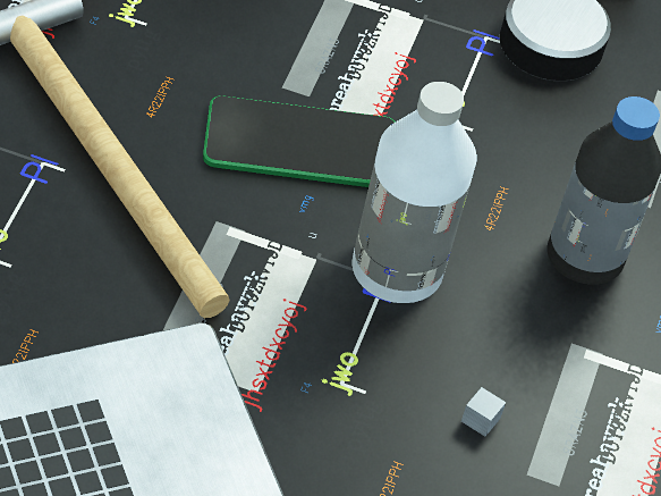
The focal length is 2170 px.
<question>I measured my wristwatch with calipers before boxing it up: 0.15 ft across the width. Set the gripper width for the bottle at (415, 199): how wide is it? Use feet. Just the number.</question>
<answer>0.2</answer>
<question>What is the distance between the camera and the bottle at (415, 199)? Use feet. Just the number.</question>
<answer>5</answer>
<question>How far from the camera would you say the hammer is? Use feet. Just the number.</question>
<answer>5.5</answer>
